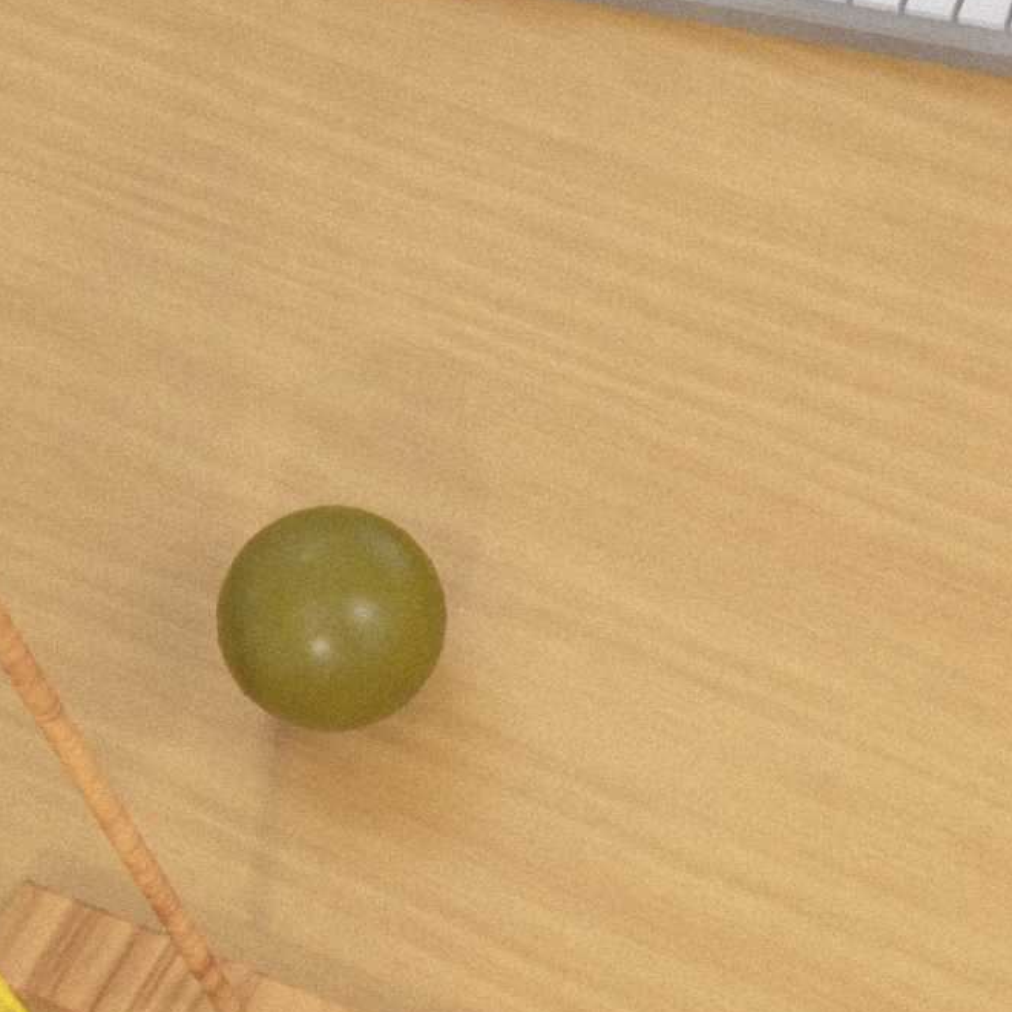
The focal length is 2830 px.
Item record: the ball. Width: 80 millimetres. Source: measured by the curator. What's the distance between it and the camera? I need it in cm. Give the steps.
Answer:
Actual size = 8.0 cm (your figure)
Edge pixels: (251, 698), (411, 538)
Apparent size = √((411 - 251)² + (698 - 538)²) = 226 px
Distance = focal length × actual size / apparent size = 2830 × 8.0 / 226 = 100.2 cm
